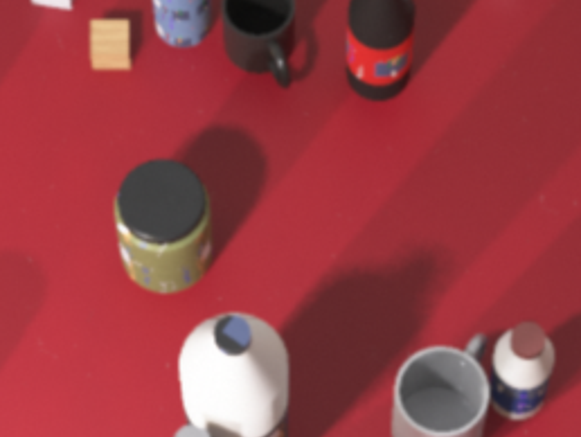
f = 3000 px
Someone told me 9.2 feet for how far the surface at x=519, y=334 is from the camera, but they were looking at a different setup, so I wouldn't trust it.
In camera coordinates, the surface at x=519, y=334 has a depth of 8.4 feet.
